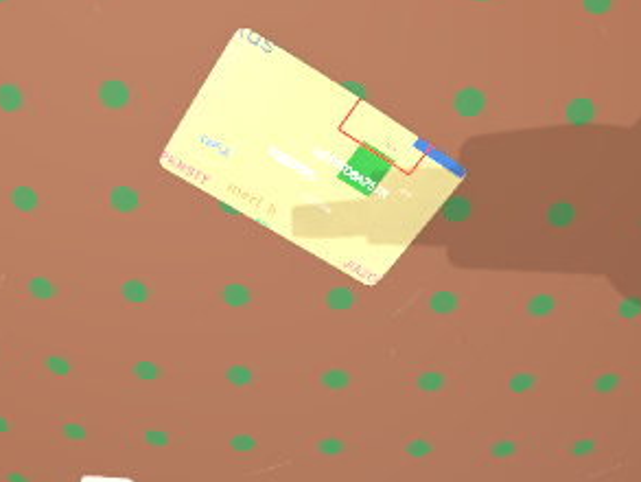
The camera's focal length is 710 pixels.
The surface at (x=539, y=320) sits 25.5 centimeters from the camera.
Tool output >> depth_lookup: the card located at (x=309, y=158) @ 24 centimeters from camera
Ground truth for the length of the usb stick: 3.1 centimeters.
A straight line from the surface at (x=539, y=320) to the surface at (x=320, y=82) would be 12.9 centimeters long.
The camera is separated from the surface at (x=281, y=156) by 24 centimeters.
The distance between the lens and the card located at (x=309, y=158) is 24 centimeters.
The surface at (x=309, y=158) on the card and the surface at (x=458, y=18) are 6.9 centimeters apart.
